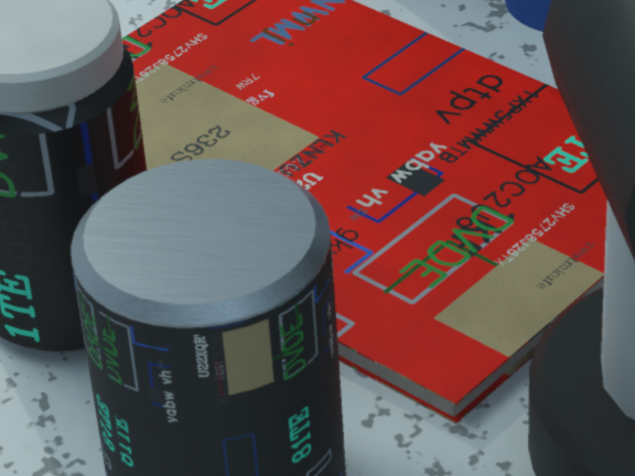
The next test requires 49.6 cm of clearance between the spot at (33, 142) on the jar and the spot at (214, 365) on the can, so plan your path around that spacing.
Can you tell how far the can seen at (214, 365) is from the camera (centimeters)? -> I'd say 62.1 cm.
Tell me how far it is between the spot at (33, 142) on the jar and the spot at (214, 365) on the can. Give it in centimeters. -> 12.1 cm or so.
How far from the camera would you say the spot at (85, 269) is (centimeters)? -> It's 62.9 cm away.
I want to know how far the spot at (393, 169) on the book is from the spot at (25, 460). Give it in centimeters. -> The distance is about 18.3 cm.
